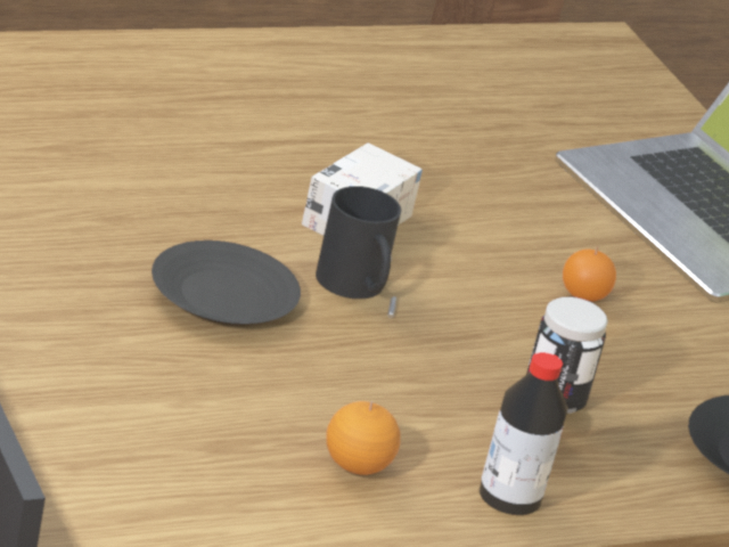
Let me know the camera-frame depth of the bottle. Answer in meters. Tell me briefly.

The camera is 2.77 metres from the bottle.

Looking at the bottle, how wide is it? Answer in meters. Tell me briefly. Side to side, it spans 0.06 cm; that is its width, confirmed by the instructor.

That 0.06 cm doesn't fit this picture. I'd estimate 0.06 metres.

